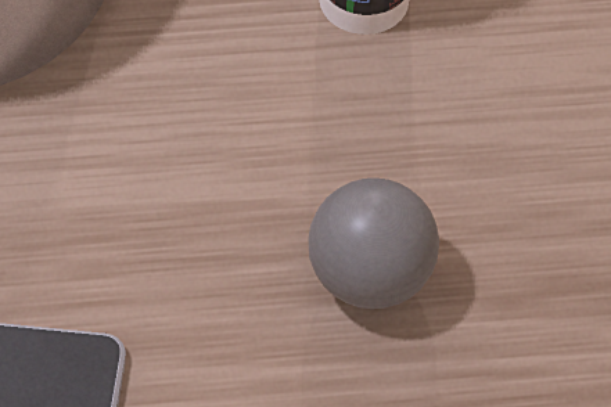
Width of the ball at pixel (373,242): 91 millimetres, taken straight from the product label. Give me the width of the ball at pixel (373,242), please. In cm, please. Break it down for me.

Actual span ≈ 9.1 cm (given)
Answer: 9.1 cm
